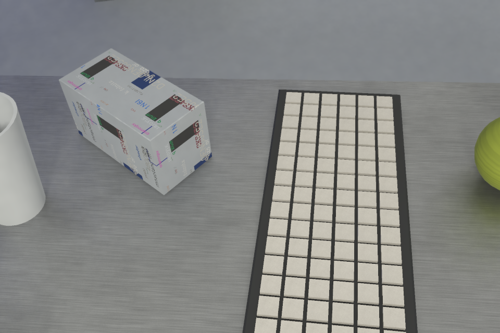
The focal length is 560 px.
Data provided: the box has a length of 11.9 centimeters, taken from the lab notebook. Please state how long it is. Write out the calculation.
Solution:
Real size ≈ 11.9 cm (from the question)
No estimate is needed, so the answer is 11.9 cm.
